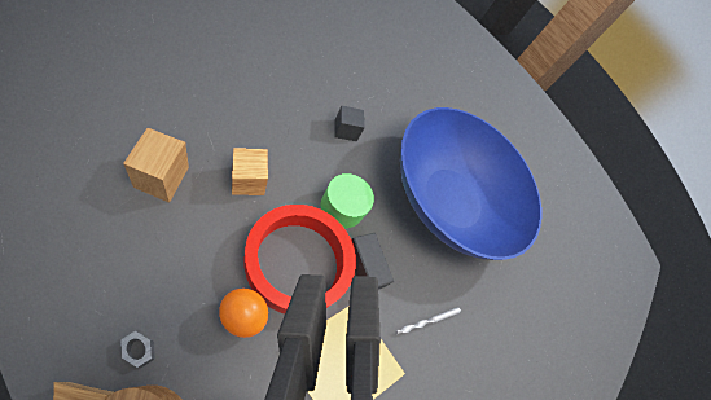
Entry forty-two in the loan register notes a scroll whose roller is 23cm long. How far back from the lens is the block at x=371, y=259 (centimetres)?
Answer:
31.1
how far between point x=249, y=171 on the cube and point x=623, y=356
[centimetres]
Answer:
60
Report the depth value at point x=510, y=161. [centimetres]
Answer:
42.2
